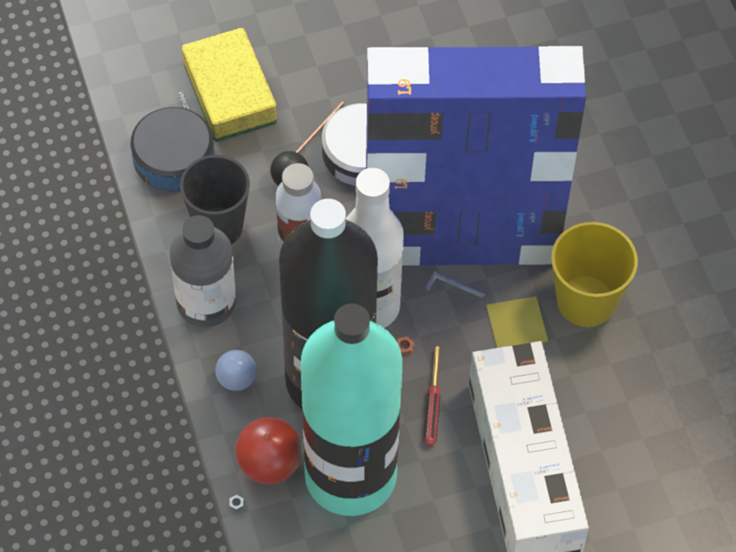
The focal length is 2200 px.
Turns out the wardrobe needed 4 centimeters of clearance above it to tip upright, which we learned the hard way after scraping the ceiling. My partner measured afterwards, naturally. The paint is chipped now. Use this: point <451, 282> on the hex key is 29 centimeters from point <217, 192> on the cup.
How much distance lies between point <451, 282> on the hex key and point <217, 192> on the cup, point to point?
29 centimeters
